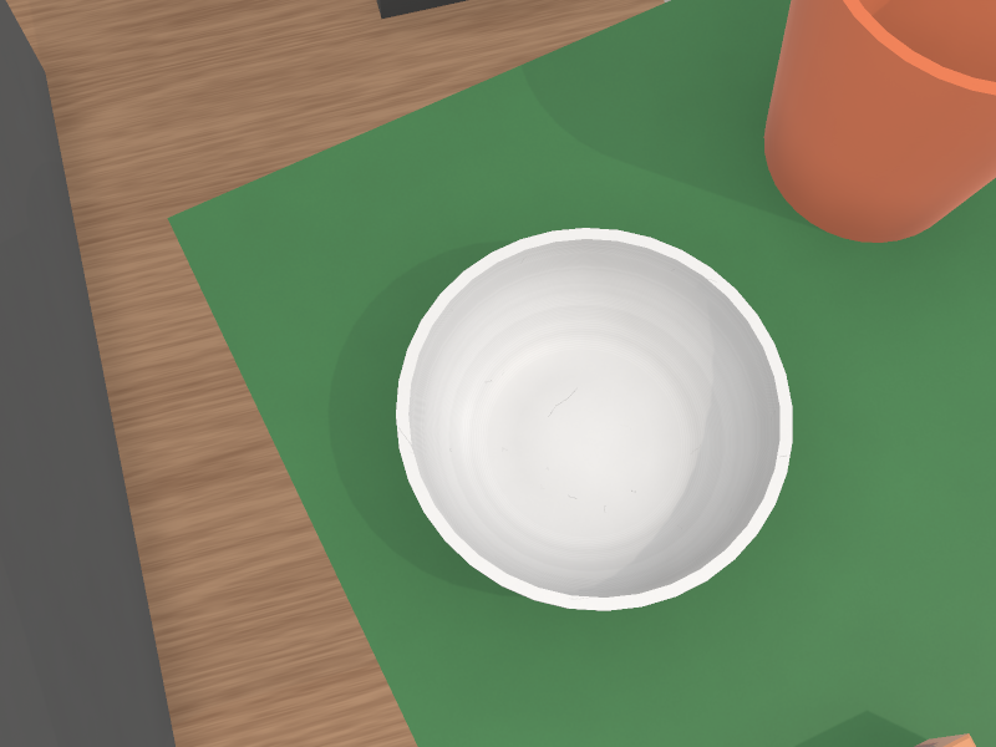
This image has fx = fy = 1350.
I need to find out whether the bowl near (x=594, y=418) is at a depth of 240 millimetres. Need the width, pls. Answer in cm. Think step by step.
Distance ~ 32.2 cm
Endpoints: (421, 505), (767, 332)
Span in pixels = sqrt((767 - 421)**2 + (505 - 332)**2) = 387 px
True span = distance * span in pixels / focal length = 32.2 * 387 / 1350 = 9.2 cm
